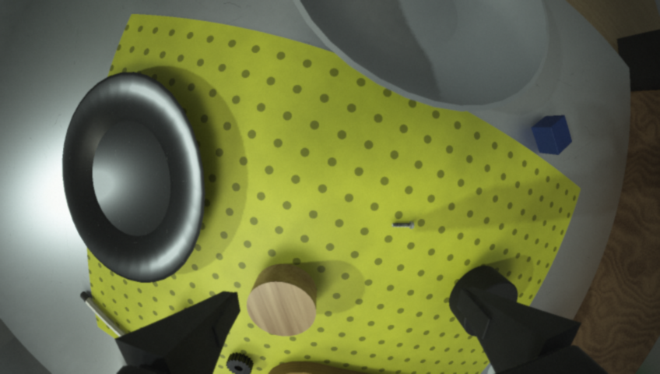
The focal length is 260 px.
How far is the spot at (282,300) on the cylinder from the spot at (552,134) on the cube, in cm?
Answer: 23.7cm.
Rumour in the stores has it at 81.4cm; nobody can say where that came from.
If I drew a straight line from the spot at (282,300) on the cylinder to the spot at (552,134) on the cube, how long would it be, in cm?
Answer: 23.7cm.
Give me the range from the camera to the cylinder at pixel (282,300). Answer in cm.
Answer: 15.8cm.
